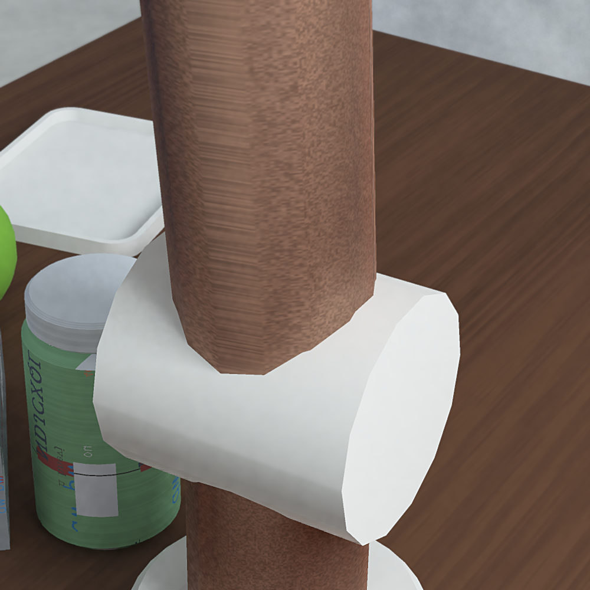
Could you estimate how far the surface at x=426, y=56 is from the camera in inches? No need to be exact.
47
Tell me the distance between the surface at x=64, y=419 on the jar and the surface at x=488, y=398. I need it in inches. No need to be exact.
10
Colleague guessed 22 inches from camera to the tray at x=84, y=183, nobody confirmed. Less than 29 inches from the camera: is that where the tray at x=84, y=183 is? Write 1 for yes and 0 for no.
0
